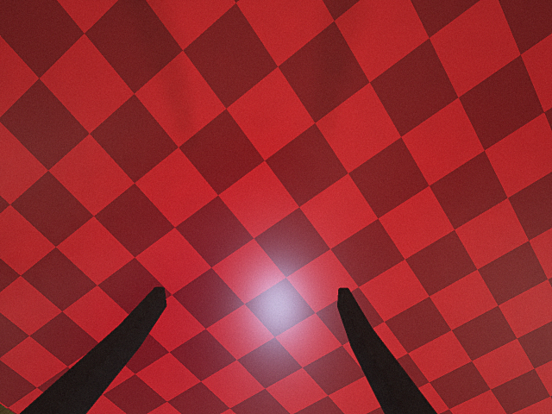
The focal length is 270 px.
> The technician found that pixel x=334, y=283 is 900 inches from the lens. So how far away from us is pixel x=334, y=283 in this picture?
It looks closer to 7.4 inches, so I'd double-check that 900 inches.
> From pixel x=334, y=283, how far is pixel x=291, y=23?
About 6.3 inches.
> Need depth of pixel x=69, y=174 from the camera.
About 6.5 inches.
